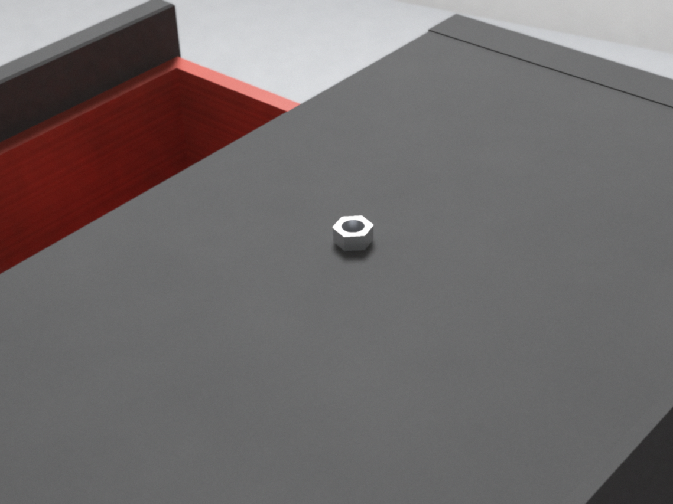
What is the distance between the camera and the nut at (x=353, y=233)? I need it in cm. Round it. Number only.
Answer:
33
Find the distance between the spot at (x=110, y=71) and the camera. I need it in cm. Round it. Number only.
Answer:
51
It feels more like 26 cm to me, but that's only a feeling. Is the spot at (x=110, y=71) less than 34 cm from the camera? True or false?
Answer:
False.
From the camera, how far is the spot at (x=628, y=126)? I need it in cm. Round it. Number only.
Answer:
38
